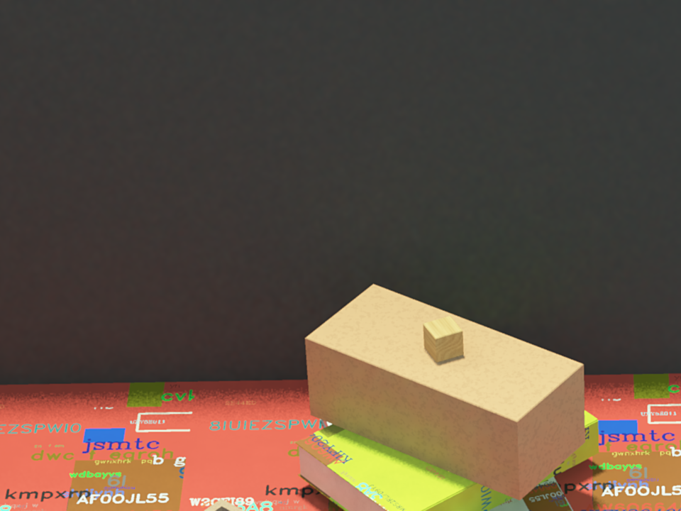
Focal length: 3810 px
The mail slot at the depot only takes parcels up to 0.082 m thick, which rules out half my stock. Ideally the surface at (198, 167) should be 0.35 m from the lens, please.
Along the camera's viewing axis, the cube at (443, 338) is 3.2 m out.
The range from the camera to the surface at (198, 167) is 3.31 m.
